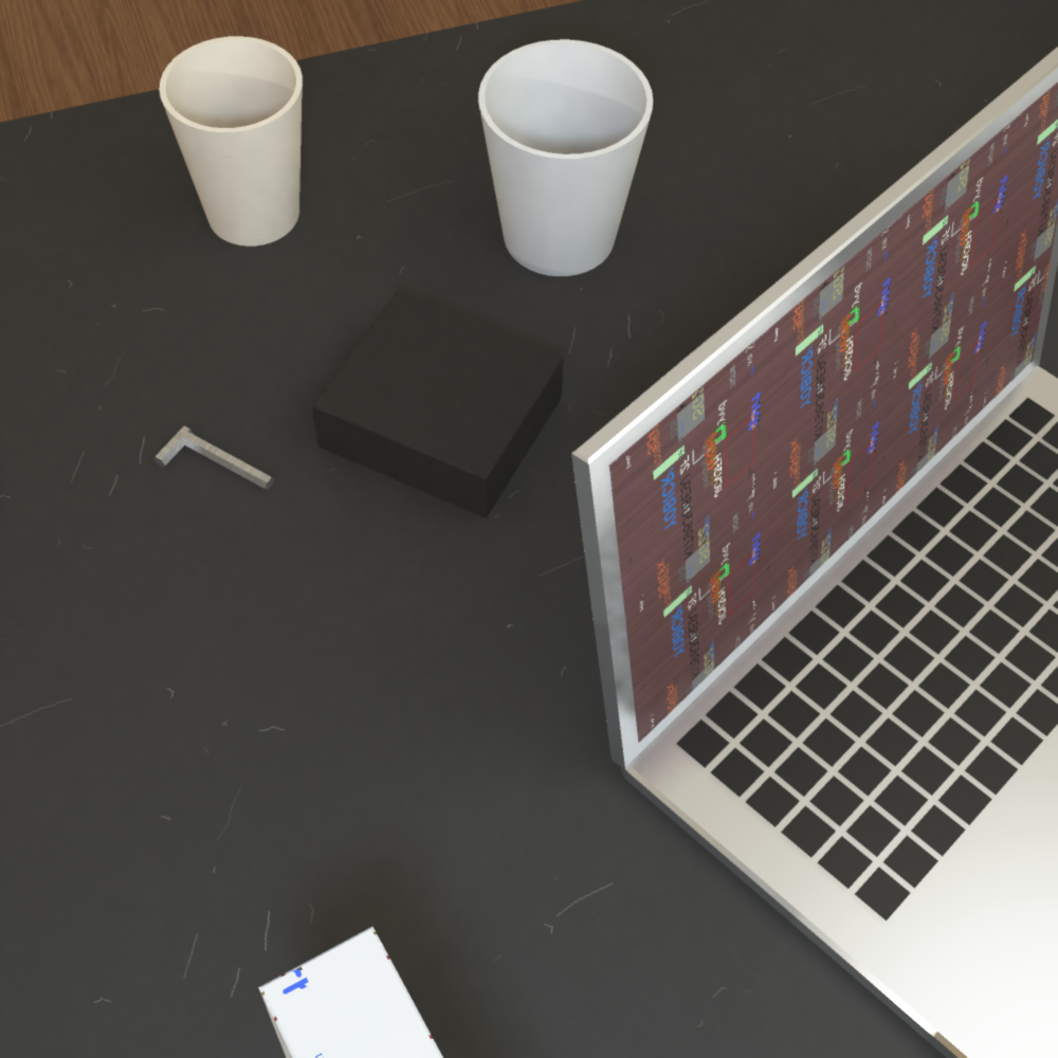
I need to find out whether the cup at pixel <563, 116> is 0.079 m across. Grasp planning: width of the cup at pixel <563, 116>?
0.077 m
